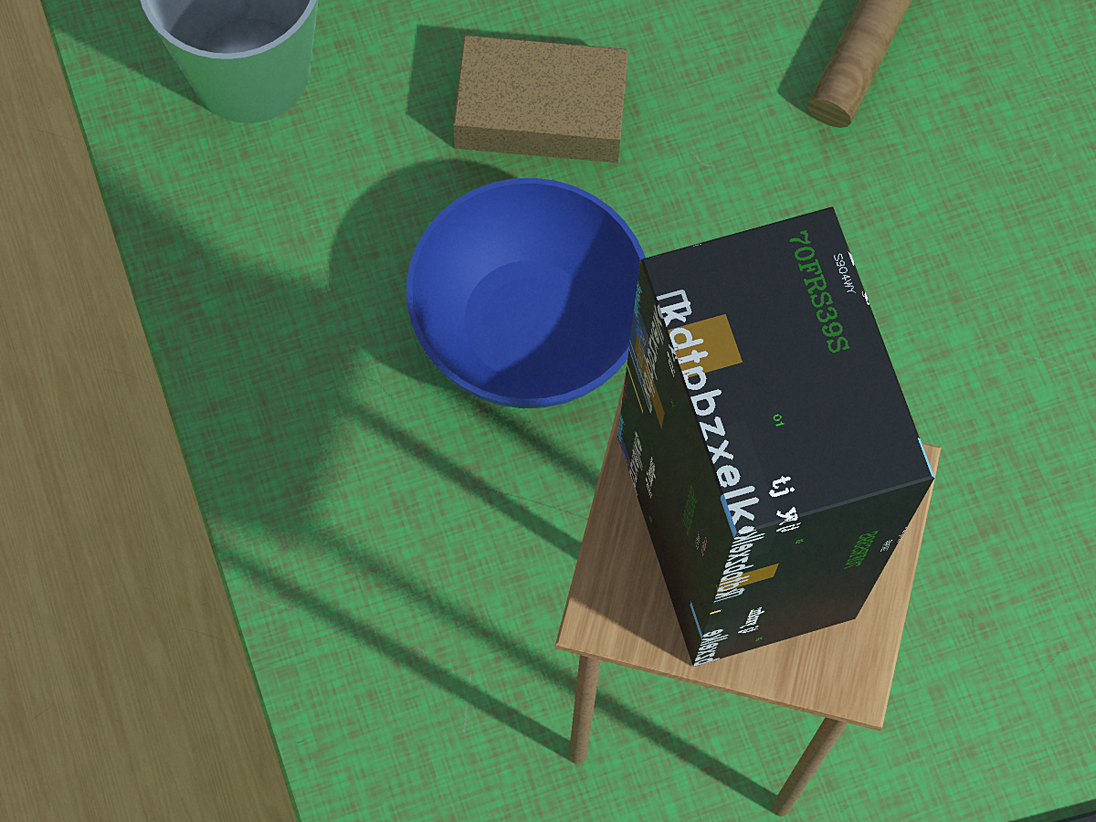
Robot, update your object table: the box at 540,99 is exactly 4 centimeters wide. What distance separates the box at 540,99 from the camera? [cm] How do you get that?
Real span ~ 4.0 cm (from the question)
Endpoints: (535, 154), (544, 42)
Apparent span = sqrt((544 - 535)**2 + (154 - 42)**2) = 112 px
Focal length ~ 2320 px
Distance = focal length * real span / apparent span = 2320 * 4.0 / 112 = 82.9 cm
